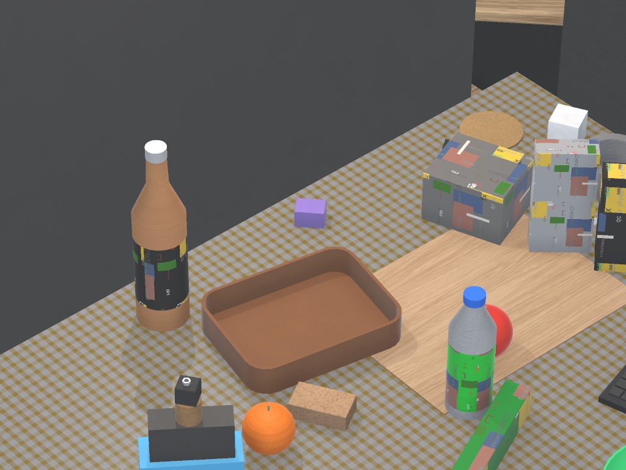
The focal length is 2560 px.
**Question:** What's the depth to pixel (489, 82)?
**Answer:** 516 centimeters

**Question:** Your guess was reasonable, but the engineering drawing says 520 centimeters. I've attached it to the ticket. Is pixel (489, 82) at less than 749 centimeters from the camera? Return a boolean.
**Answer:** true

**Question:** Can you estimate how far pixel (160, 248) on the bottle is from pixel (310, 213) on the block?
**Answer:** 34 centimeters

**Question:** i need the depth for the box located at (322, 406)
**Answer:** 348 centimeters

